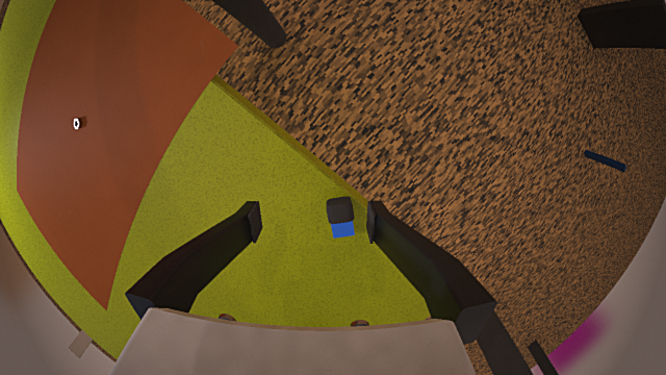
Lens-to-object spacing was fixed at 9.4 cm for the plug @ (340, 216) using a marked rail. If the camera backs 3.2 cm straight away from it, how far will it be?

12.6 cm

